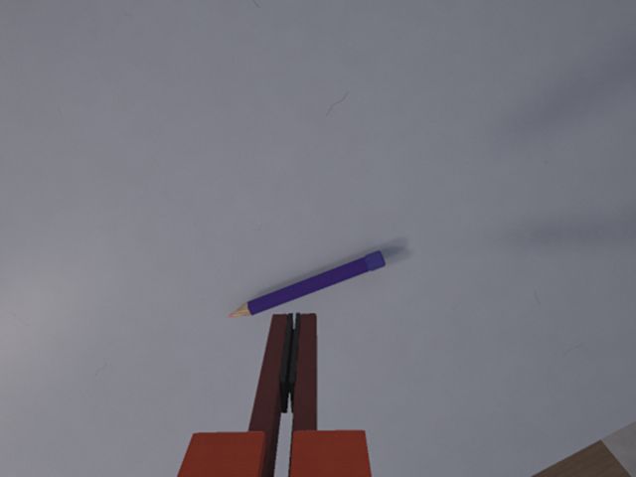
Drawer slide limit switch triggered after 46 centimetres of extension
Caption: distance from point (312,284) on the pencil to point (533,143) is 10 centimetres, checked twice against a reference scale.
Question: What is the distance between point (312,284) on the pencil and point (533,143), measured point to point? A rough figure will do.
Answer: 10 centimetres

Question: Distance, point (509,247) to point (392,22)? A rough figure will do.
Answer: ~10 centimetres

